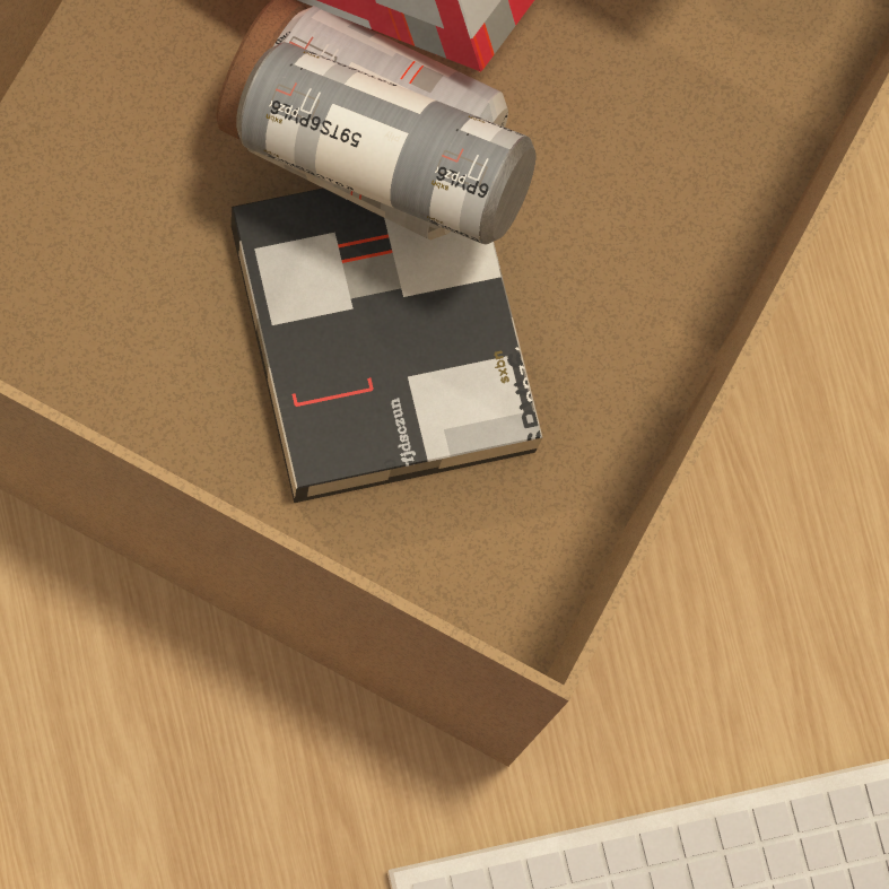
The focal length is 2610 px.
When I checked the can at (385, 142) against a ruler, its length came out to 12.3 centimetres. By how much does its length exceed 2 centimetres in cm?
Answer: 10.3
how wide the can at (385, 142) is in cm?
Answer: 4.5
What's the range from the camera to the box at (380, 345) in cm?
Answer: 114.8
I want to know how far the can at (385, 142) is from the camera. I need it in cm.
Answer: 104.8
